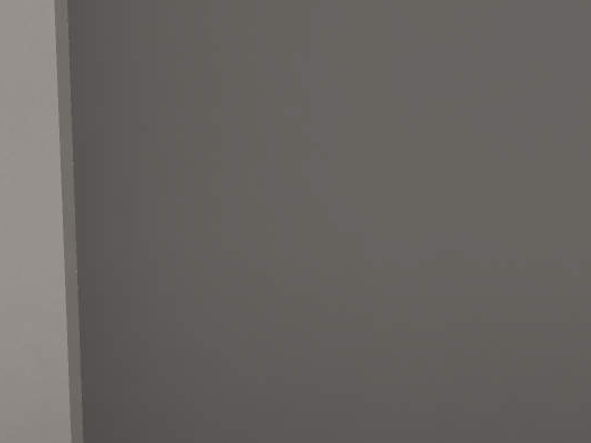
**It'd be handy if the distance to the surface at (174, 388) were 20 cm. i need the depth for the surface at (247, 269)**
20.2 cm

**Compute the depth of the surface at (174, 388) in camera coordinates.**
20.6 cm

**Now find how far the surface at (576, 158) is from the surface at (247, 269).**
4.3 cm

